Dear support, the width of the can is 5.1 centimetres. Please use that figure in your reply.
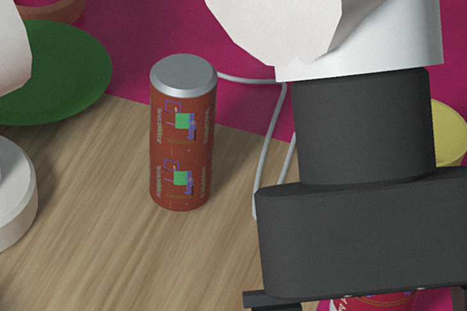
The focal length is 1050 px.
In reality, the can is 5.1 centimetres wide.
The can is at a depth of 81.9 centimetres.
